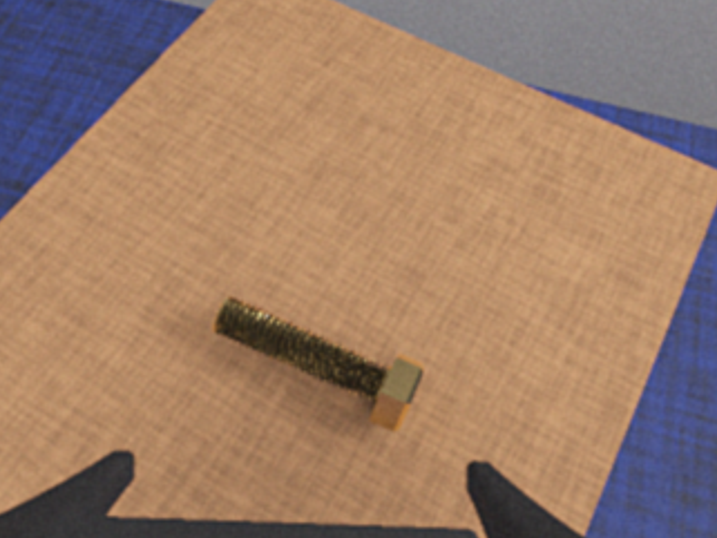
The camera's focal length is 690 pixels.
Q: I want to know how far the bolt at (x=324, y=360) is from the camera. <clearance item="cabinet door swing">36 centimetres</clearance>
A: Maybe 30.8 centimetres.
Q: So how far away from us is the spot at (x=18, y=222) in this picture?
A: Maybe 35.4 centimetres.
